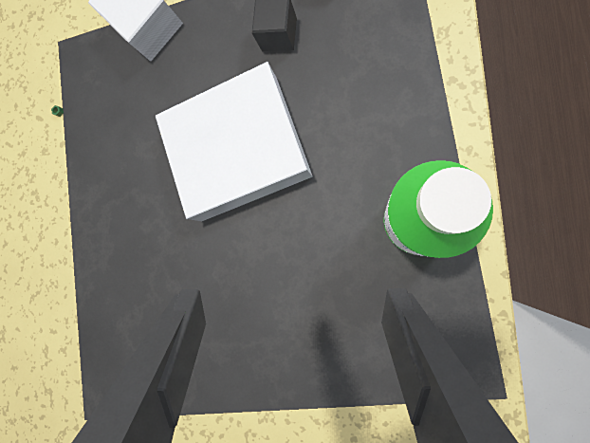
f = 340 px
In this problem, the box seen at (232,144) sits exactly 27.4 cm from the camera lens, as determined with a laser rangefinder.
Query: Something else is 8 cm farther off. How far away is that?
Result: 35.4 cm
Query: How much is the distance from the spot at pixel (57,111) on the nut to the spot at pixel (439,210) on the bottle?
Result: approximately 38.4 cm
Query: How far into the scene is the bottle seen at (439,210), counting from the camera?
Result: approximately 15.4 cm
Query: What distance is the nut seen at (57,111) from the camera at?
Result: approximately 35.1 cm
